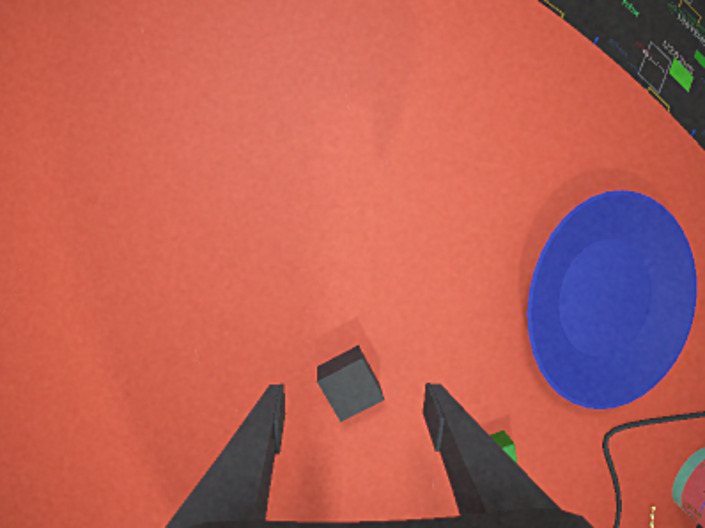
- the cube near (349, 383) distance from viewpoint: 10.4in
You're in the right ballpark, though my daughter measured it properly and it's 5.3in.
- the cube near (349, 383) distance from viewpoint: 5.3in
